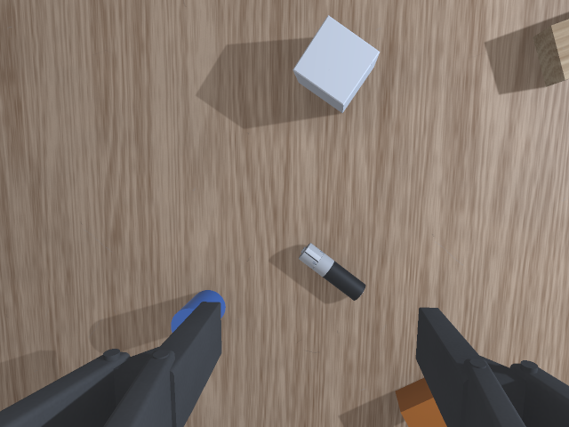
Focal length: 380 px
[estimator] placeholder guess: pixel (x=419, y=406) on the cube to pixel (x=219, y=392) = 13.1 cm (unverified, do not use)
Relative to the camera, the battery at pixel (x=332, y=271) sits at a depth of 26.1 cm.
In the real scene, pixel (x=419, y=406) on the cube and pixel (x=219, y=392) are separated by 15 cm, point to point.
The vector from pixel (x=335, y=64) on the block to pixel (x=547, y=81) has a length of 14.3 cm.
